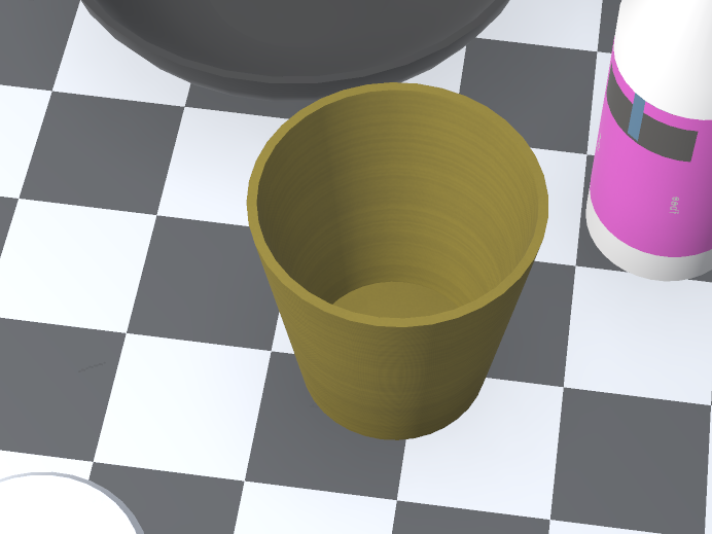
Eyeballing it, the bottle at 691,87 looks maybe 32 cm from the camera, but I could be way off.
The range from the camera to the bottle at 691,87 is 56 cm.
